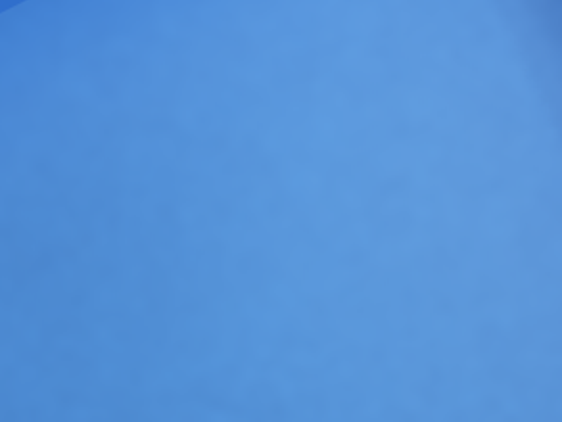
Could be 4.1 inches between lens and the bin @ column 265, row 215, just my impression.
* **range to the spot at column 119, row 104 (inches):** 9.2
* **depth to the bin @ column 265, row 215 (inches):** 9.4
